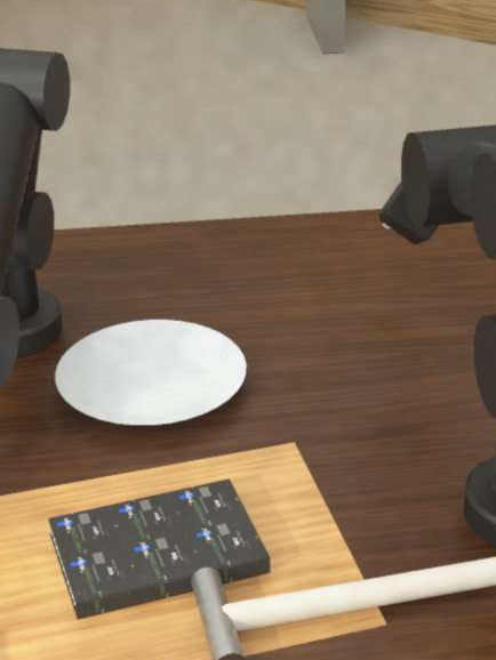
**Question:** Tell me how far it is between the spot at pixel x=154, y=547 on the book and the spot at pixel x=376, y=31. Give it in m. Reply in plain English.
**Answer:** The vector from the spot at pixel x=154, y=547 on the book to the spot at pixel x=376, y=31 has a length of 3.44 meters.

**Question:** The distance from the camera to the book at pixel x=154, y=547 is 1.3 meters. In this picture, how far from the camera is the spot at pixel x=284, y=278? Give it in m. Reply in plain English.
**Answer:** The distance from the camera to the spot at pixel x=284, y=278 is 1.75 meters.

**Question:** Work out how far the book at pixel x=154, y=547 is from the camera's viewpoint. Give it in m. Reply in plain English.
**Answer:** The book at pixel x=154, y=547 sits 1.3 meters from the camera.

